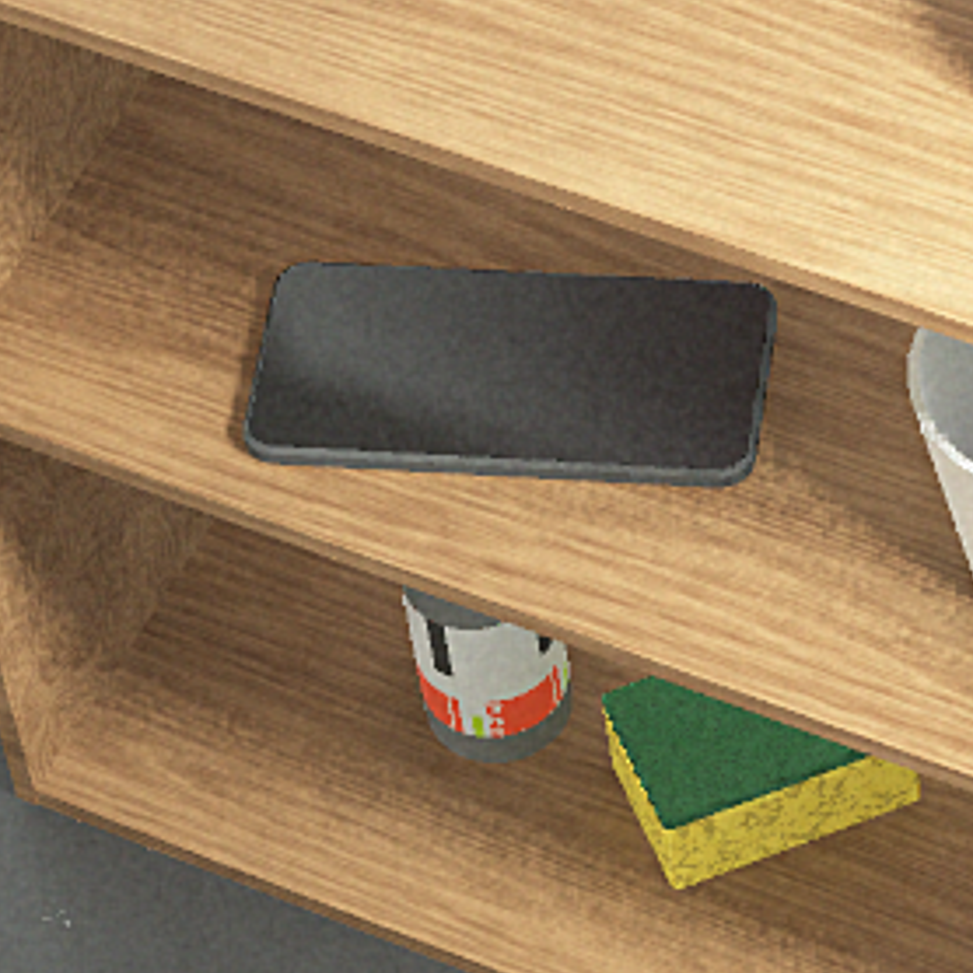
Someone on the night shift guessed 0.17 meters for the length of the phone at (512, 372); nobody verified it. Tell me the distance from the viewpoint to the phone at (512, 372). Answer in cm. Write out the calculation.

Physical span ~ 15.6 cm
Edge pixels: (256, 362), (763, 386)
Apparent span = sqrt((763 - 256)**2 + (386 - 362)**2) = 508 px
Focal length ~ 6760 px
Distance from the camera = focal length * physical span / apparent span = 6760 * 15.6 / 508 = 207.6 cm
